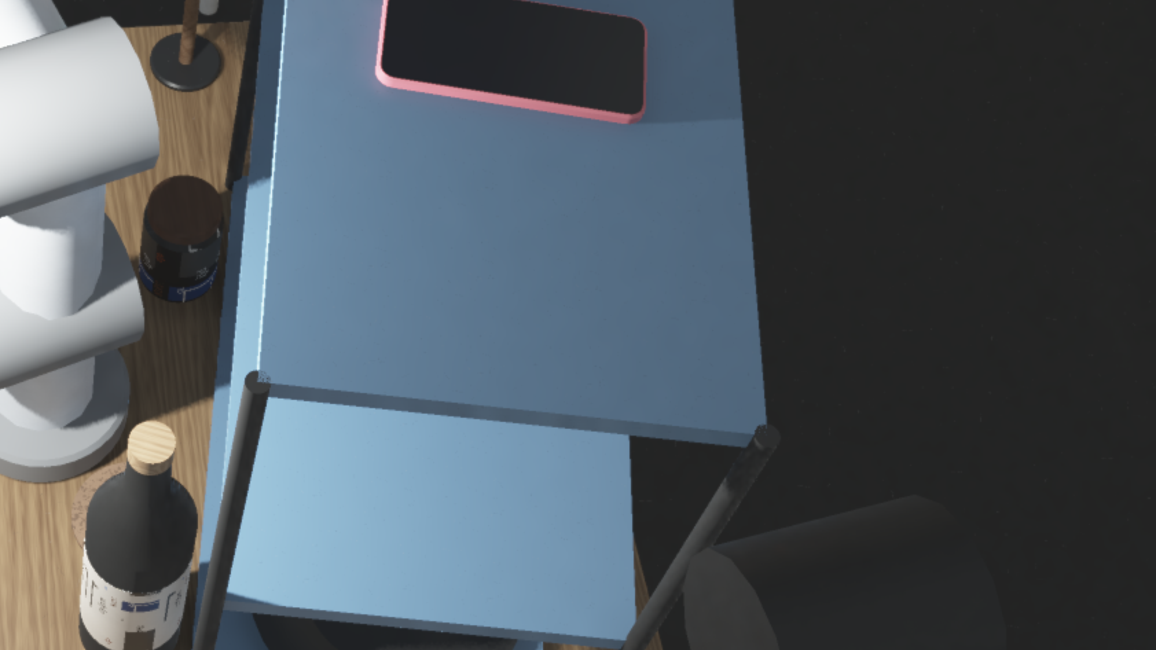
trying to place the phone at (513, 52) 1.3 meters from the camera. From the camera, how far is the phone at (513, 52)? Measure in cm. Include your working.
Actual size ≈ 15.2 cm
Edges: (381, 31), (645, 73)
Apparent size = √((645 − 381)² + (73 − 31)²) = 267 px
Focal length ≈ 2140 px
Depth = focal length × actual size / apparent size = 2140 × 15.2 / 267 = 121.8 cm
